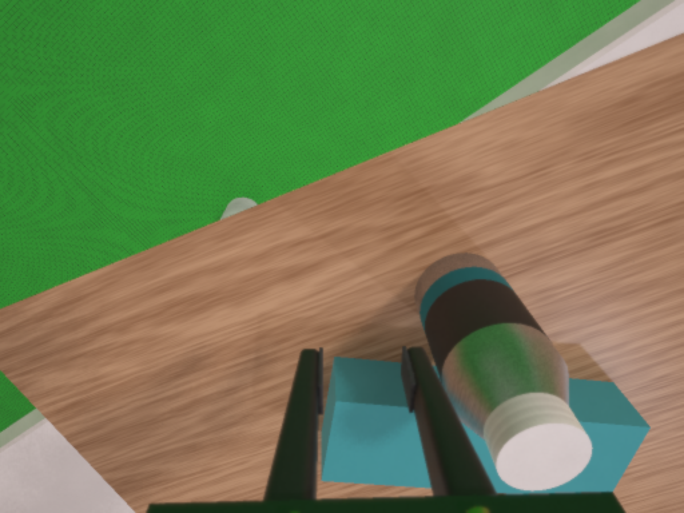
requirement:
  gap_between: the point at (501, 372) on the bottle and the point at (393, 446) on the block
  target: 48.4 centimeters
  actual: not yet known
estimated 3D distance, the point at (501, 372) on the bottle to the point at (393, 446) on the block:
10.2 centimeters
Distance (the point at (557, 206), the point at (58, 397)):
28.1 centimeters
